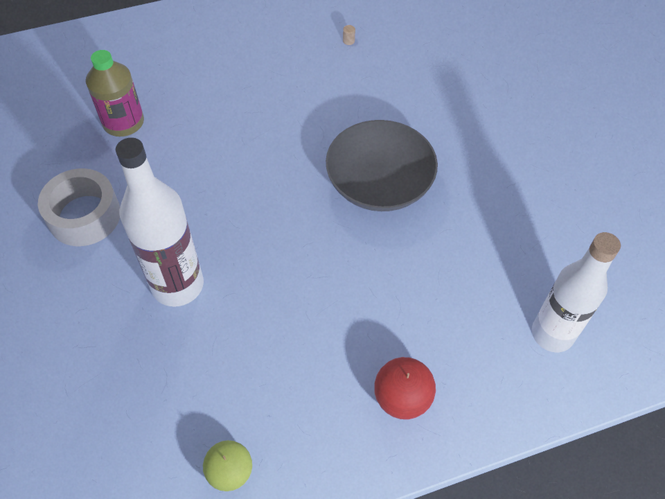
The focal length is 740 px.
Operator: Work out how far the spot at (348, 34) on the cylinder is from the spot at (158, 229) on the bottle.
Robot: roughly 0.596 m
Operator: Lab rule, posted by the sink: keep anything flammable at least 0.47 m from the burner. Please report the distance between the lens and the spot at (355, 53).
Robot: Approximately 1.307 m.
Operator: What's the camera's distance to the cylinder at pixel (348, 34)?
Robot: Estimated at 1.297 m.
